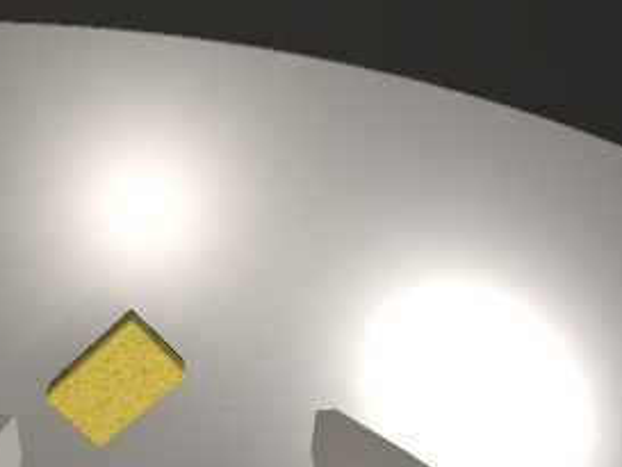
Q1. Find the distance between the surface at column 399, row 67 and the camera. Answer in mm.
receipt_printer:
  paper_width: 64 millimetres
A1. 1344 millimetres

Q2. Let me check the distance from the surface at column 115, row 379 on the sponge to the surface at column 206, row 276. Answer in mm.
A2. 97 millimetres

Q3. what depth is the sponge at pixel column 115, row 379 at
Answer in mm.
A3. 367 millimetres

